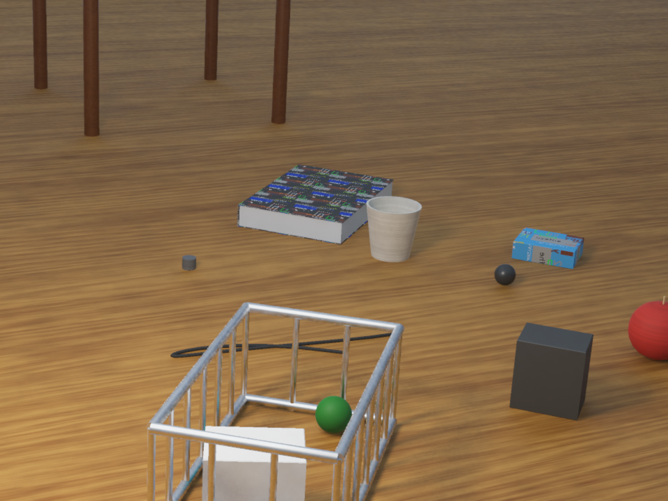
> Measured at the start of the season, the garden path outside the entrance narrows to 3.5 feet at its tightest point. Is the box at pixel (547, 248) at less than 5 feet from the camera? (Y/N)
N
